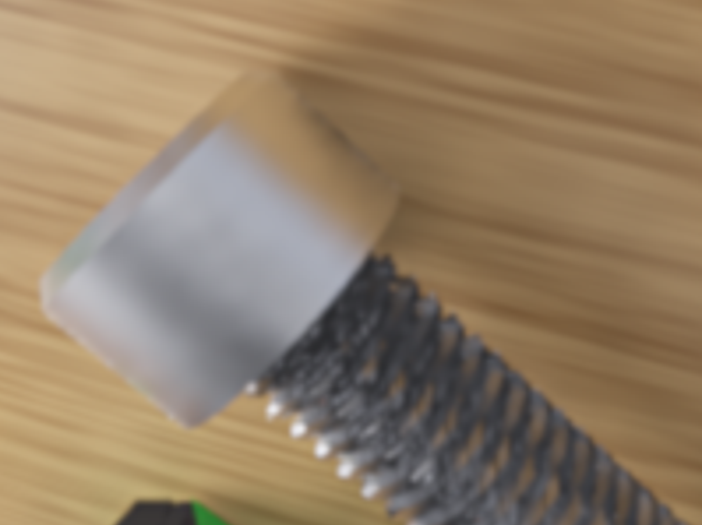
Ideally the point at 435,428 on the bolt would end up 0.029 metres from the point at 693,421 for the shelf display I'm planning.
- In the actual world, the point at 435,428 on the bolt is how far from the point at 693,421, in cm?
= 3.6
